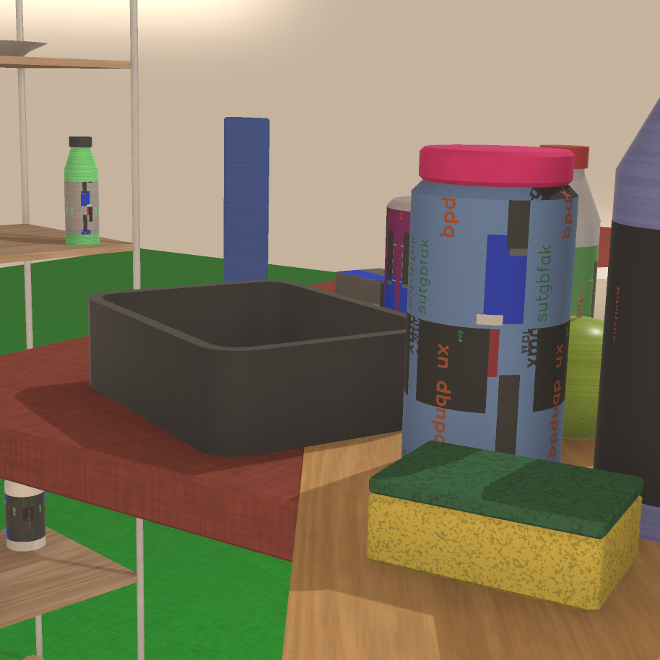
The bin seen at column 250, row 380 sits 560mm from the camera.
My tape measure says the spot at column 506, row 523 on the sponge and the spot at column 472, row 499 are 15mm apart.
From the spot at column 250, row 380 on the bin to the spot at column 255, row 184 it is 2083mm.
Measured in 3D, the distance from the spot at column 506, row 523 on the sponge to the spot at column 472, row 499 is 15mm.
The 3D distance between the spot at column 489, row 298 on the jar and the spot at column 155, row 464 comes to 185mm.
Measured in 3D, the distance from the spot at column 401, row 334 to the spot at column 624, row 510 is 213mm.
